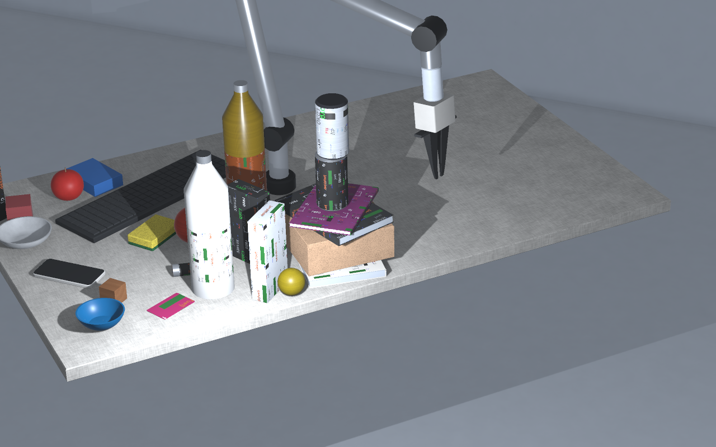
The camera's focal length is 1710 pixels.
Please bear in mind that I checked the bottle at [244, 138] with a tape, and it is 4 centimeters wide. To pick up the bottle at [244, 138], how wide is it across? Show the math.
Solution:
True span = 4.0 cm (from the question)
No estimate is needed, so the answer is 4.0 cm.
